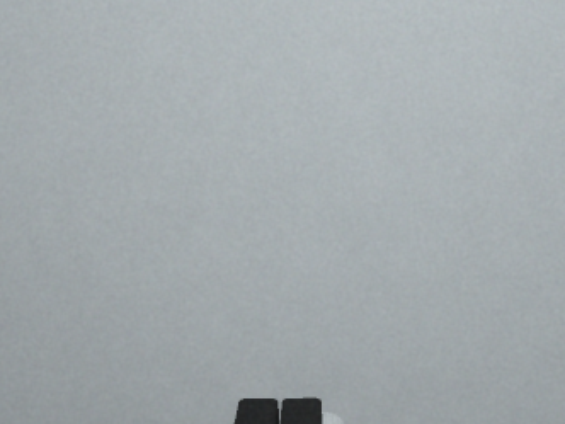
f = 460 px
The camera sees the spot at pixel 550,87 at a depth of 0.166 meters.
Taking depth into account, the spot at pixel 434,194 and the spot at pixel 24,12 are 0.174 meters apart.
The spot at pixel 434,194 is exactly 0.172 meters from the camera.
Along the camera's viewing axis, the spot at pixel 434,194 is 0.172 meters out.
